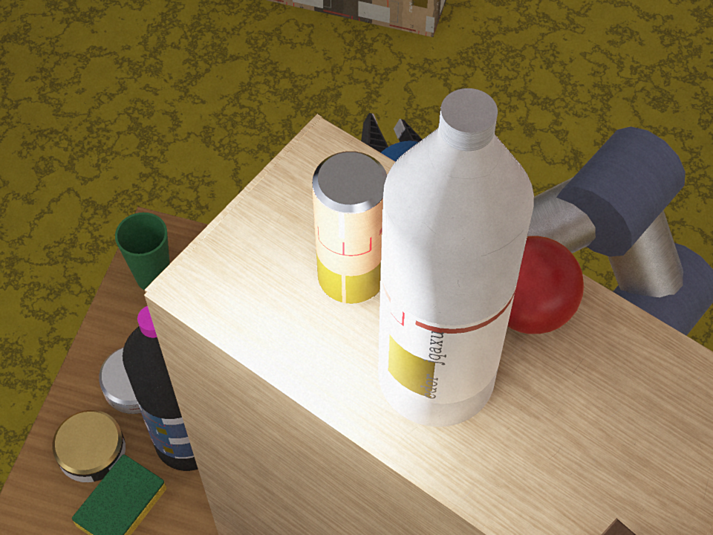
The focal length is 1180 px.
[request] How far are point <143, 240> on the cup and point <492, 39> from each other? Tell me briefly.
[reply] Approximately 170.1 cm.
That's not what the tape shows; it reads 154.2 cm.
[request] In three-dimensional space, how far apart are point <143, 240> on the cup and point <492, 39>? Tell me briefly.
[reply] Based on your figure, 154.2 cm.
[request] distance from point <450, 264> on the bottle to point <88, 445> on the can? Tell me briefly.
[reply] Straight line: 80.2 cm.
